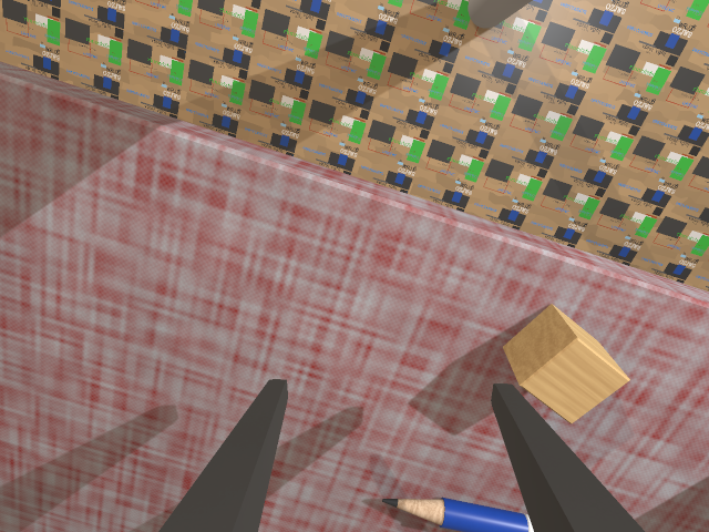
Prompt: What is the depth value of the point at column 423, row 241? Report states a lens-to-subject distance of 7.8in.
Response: 7.8in.

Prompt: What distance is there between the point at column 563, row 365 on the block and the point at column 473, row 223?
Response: It comes to 2.9in.

